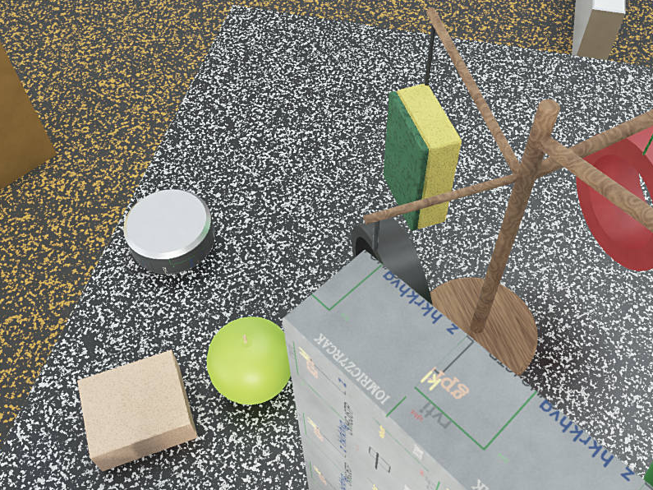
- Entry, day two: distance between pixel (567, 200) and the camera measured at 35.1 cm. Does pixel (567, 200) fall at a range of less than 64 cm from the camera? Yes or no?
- Yes
